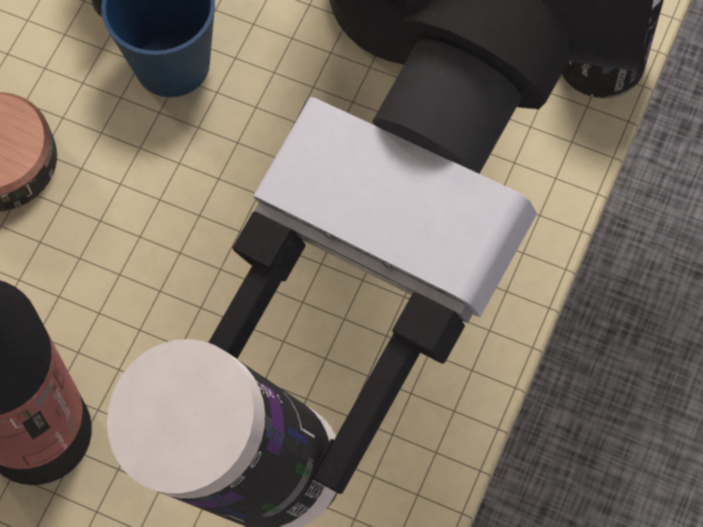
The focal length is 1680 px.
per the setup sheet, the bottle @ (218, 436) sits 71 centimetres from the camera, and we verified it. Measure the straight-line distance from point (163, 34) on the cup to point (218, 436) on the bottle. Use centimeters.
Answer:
I get 62.9 centimetres.
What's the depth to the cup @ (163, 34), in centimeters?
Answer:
That's 128.1 centimetres.
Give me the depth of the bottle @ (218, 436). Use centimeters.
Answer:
71 centimetres from the camera.
